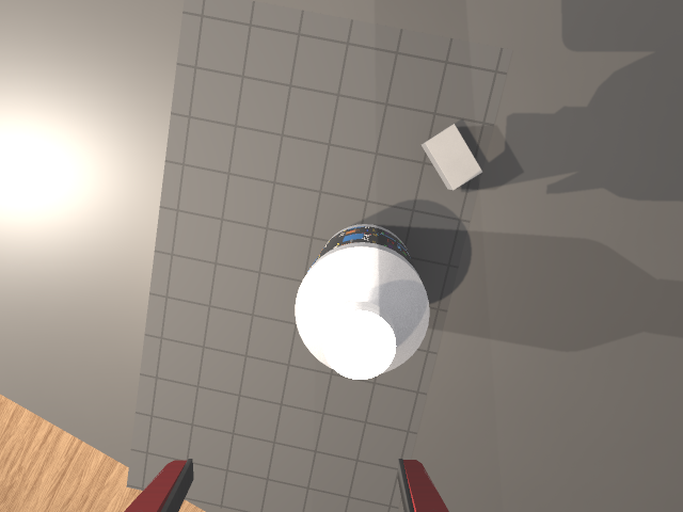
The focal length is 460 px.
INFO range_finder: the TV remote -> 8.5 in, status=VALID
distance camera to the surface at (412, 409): 14 in
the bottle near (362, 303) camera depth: 8 in
